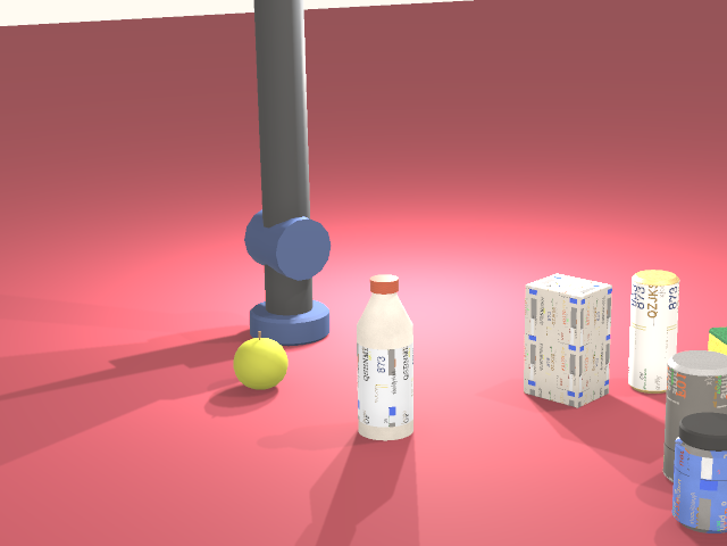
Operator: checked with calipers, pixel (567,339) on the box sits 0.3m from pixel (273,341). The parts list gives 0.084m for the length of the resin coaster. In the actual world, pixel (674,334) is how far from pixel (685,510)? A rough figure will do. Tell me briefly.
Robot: It comes to 0.3m.
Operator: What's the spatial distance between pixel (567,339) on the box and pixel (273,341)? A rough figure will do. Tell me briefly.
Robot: The stated value is 0.3m.
